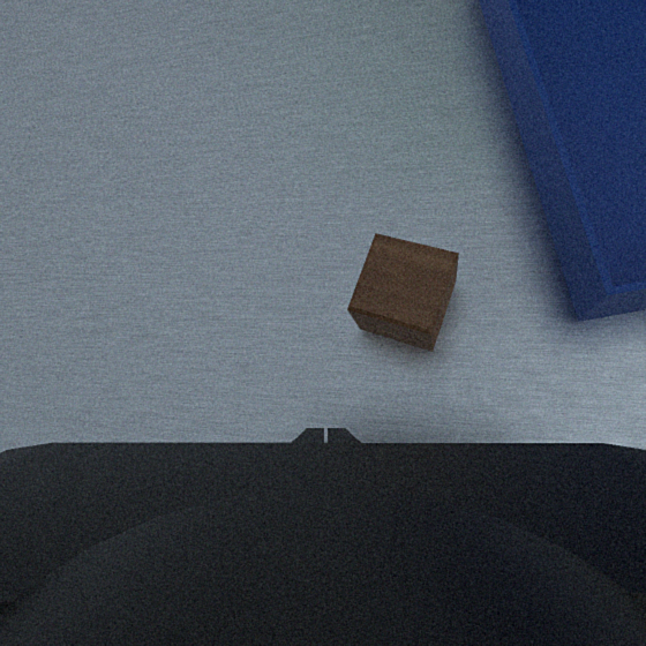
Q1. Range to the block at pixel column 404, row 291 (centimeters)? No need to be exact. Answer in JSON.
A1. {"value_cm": 17}

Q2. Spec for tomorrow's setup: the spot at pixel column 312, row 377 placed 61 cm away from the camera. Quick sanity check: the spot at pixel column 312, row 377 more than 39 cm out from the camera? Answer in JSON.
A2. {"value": false}

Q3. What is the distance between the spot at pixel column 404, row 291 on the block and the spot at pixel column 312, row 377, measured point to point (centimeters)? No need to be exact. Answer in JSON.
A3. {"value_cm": 6}

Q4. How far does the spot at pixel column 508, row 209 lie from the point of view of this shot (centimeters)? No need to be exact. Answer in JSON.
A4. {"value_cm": 20}

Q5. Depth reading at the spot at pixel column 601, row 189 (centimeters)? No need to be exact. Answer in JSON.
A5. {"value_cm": 19}

